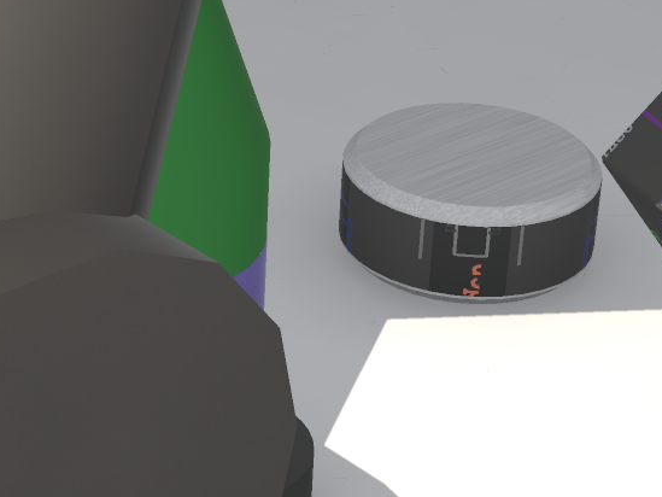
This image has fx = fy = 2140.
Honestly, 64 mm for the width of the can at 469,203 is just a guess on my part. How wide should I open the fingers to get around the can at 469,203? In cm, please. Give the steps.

Depth ≈ 69.3 cm
Endpoints: (341, 193), (597, 213)
Size in pixels = √((597 − 341)² + (213 − 193)²) = 257 px
Actual size = depth × size in pixels ÷ focal length = 69.3 × 257 ÷ 2140 = 8.3 cm
